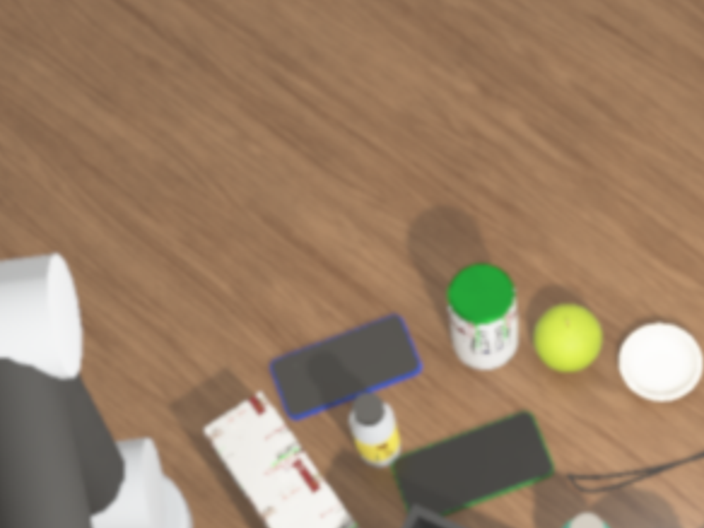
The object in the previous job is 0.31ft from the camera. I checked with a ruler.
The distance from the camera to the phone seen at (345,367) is 5.6ft.
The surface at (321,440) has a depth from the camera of 5.5ft.
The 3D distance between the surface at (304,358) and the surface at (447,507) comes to 0.7ft.
